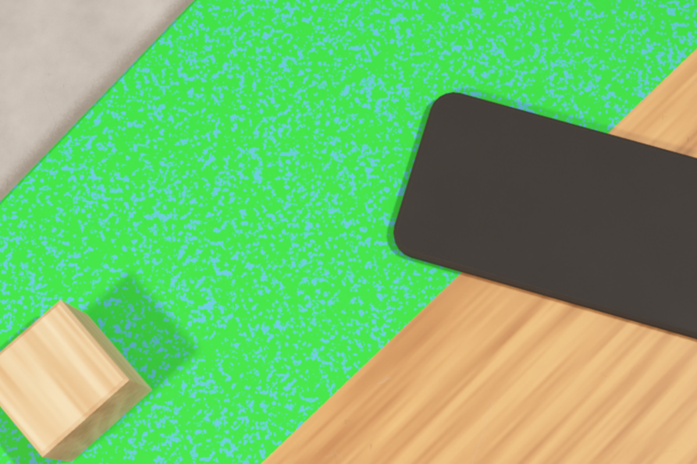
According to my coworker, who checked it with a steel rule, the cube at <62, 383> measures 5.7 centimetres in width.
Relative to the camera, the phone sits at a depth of 71.1 centimetres.
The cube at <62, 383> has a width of 5.7 centimetres.
